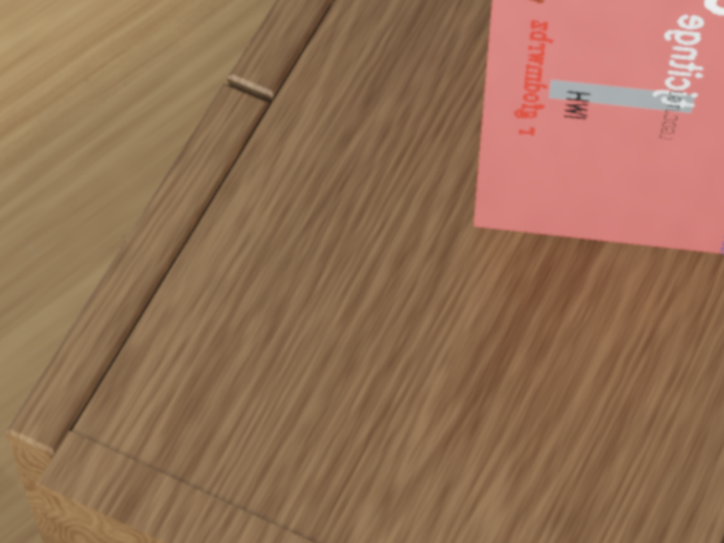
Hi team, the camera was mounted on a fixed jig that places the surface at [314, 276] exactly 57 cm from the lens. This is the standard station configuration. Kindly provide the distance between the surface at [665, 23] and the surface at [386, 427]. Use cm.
roughly 12.6 cm
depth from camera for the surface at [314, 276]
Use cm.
57 cm
